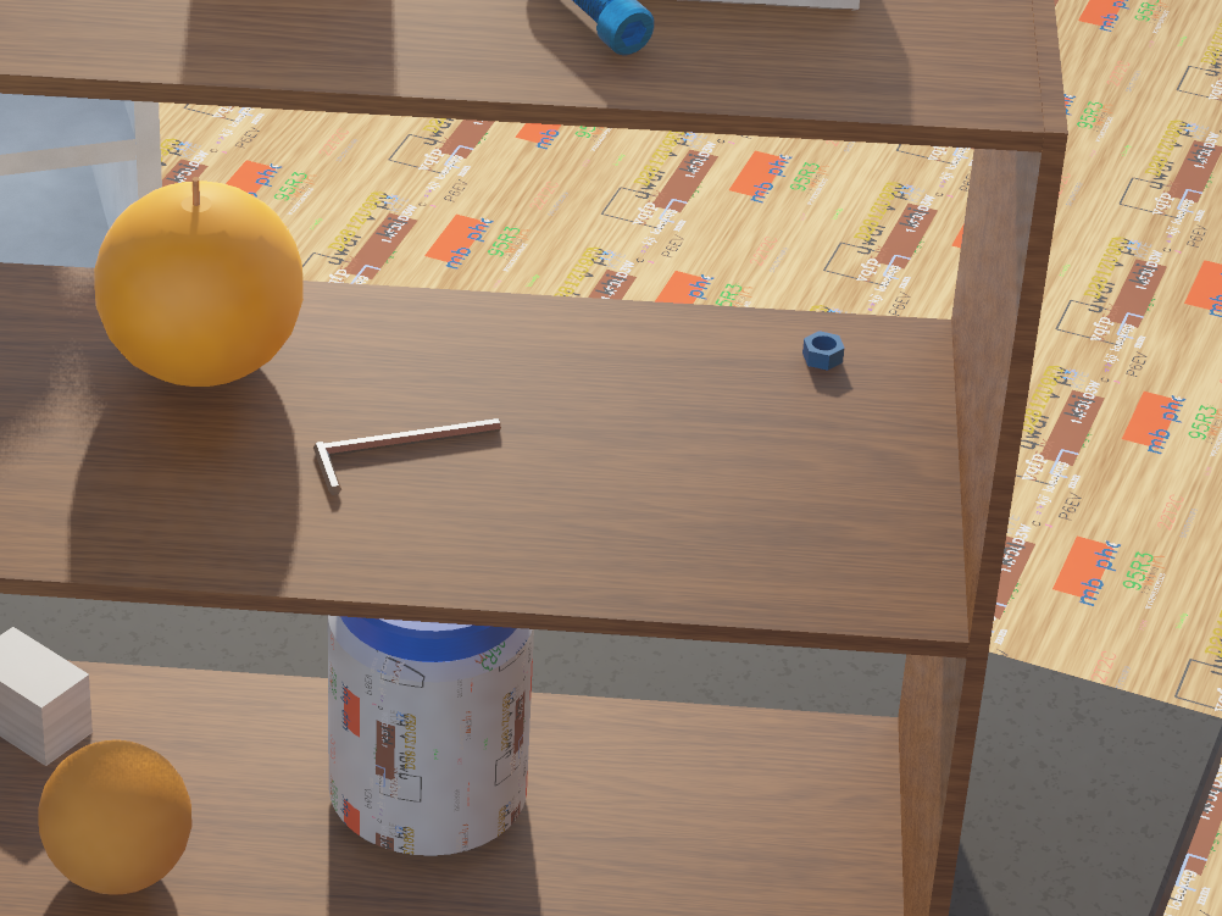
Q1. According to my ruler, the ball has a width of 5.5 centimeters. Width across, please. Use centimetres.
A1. 5.5 centimeters

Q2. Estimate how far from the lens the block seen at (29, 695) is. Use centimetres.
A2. Approx. 132.7 centimeters

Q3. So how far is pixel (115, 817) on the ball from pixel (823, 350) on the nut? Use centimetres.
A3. Approx. 30.1 centimeters

